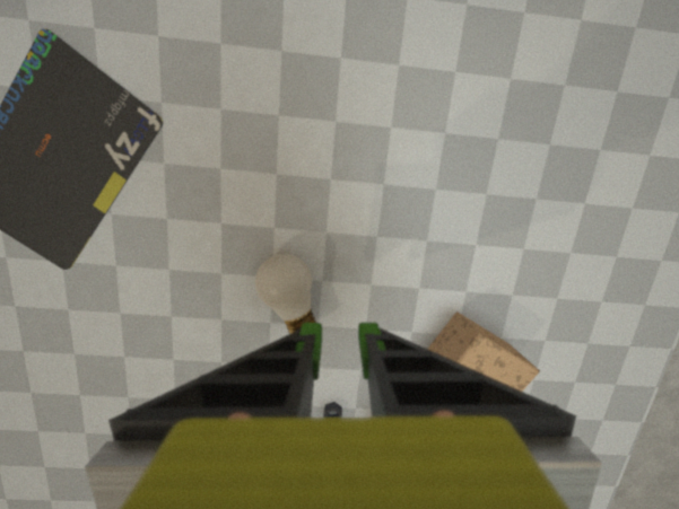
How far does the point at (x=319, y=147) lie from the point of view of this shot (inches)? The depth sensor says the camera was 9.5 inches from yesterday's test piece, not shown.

5 inches

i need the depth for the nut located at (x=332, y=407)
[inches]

6.1 inches

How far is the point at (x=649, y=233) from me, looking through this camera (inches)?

5.7 inches

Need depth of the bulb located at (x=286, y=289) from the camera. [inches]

4.6 inches

